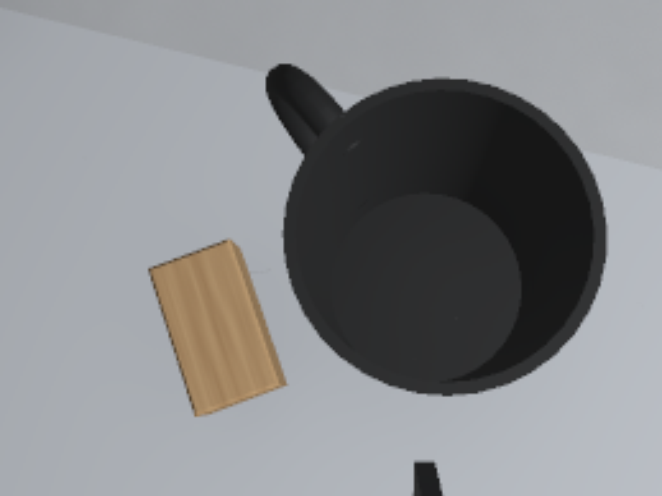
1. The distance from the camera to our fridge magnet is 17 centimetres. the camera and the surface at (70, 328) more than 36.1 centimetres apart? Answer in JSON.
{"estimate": false}
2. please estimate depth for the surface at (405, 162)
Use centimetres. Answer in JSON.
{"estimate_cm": 25.1}
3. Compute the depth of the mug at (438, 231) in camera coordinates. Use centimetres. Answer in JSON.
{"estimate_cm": 29.4}
